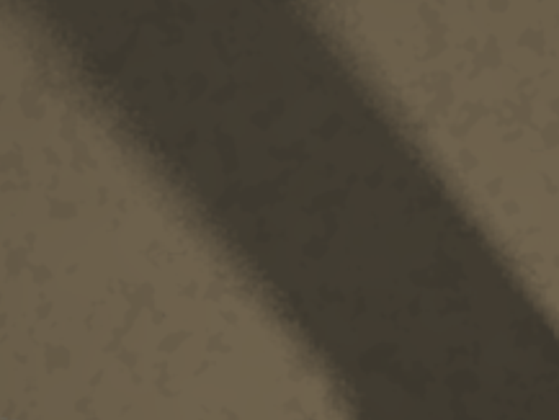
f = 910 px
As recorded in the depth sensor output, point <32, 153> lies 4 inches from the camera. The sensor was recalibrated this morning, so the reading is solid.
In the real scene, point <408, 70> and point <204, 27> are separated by 1 inch, point to point.
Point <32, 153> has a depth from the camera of 4 inches.
